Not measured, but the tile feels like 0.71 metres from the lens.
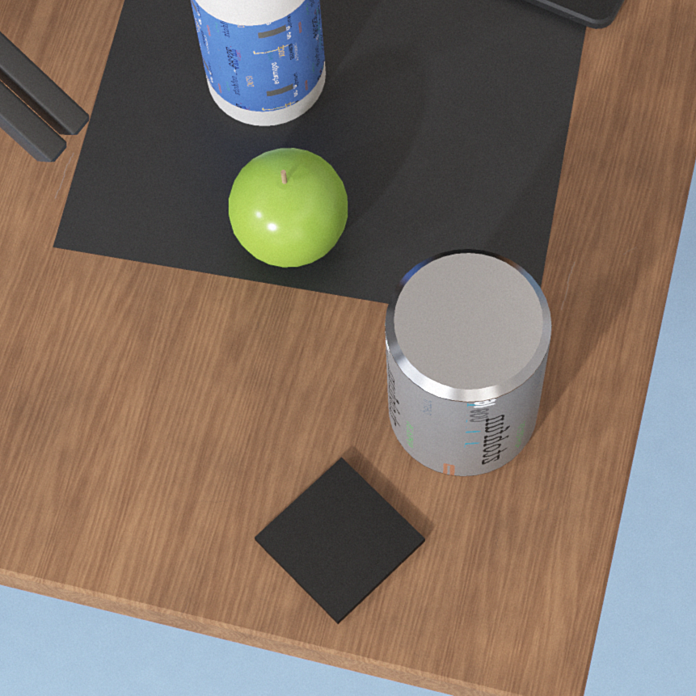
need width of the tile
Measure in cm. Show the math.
Depth ≈ 88.6 cm
Endpoints: (296, 581), (382, 497)
Apparent span = √((382 − 296)² + (581 − 497)²) = 120 px
Focal length ≈ 1840 px
Actual span = depth × apparent span ÷ focal length = 88.6 × 120 ÷ 1840 = 5.8 cm
